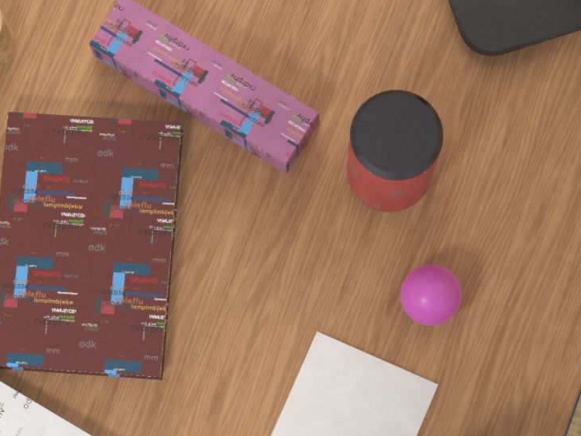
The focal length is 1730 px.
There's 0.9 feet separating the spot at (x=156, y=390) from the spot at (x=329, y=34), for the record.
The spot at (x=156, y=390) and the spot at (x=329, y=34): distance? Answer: 0.9 feet.
